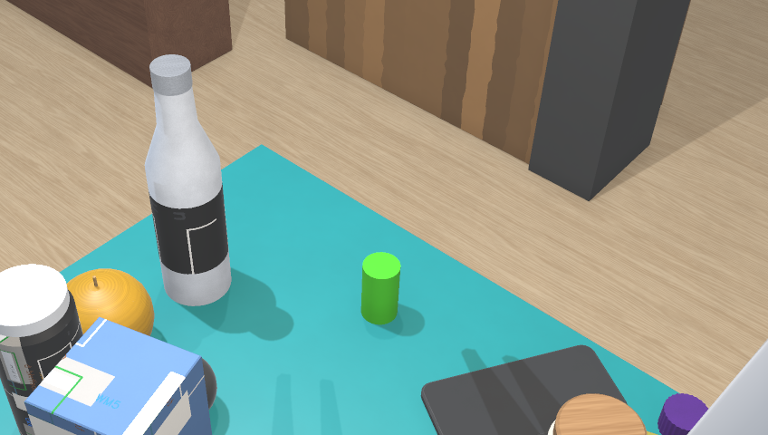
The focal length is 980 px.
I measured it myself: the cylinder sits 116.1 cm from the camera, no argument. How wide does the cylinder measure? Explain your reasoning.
Depth = 116.1 cm (given)
Edge pixels: (361, 287), (398, 288)
Apparent size = √((398 − 361)² + (288 − 287)²) = 37 px
Physical size = depth × apparent size / focal length = 116.1 × 37 / 980 = 4.4 cm
